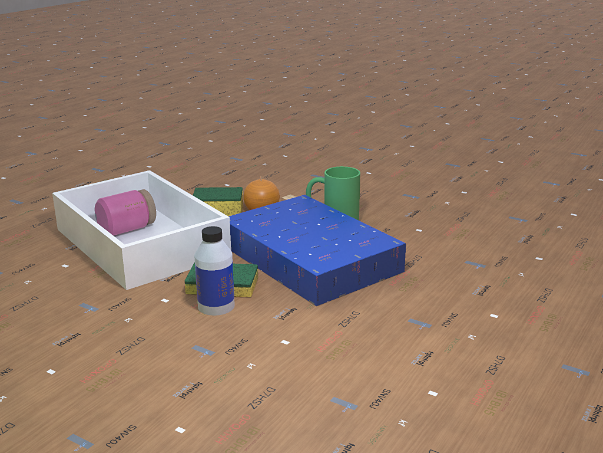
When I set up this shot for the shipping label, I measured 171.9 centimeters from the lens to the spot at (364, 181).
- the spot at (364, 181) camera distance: 171.9 centimeters
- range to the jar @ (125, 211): 142.6 centimeters
